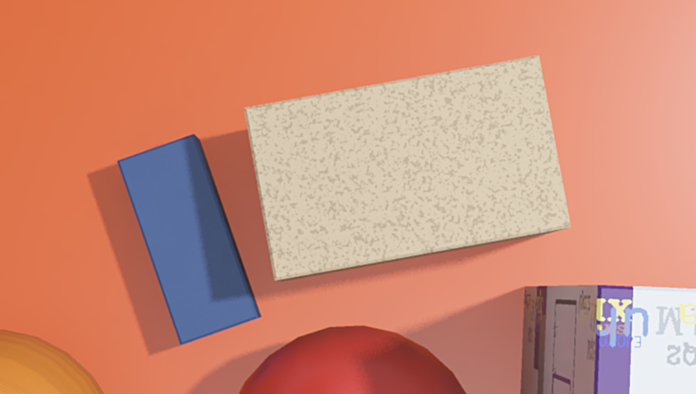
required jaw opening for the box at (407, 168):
2 in
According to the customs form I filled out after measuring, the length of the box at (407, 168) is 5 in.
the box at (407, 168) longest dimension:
5 in
